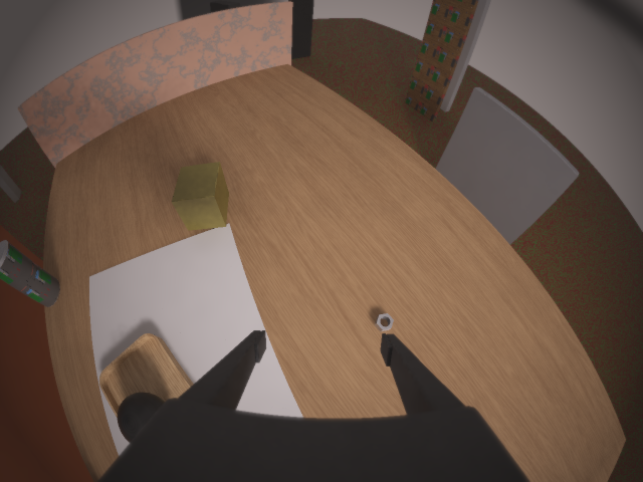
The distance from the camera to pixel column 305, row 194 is 39.9cm.
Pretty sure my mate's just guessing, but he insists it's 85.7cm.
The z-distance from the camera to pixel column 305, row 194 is 39.9cm.
